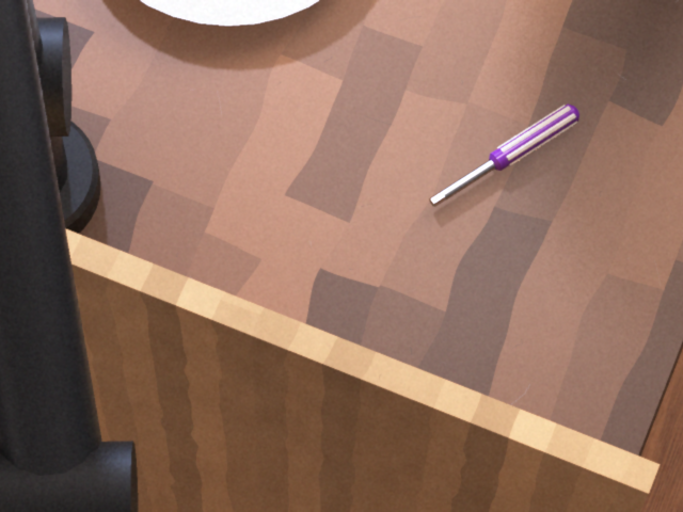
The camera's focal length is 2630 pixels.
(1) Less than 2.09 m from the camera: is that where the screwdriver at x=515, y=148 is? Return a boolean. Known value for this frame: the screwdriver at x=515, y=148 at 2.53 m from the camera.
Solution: false
